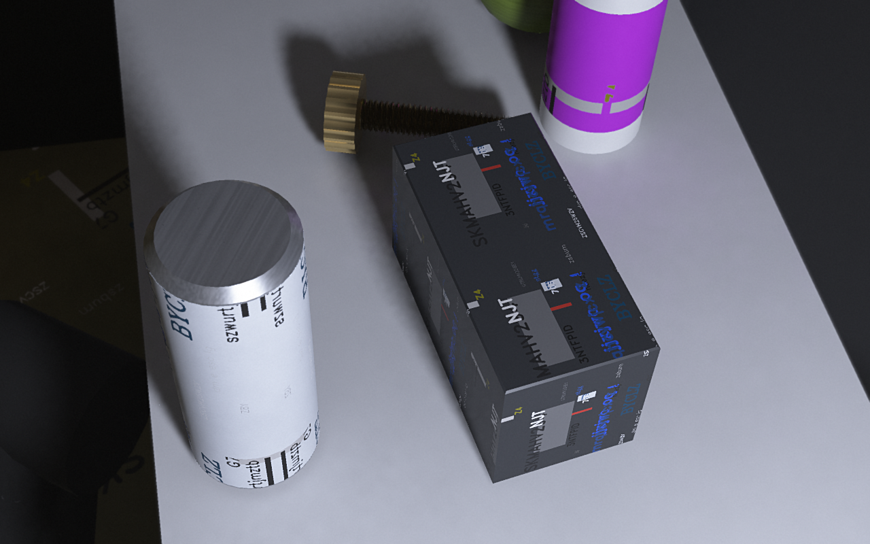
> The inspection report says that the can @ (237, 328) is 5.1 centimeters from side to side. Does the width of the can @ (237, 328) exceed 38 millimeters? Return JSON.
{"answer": true}
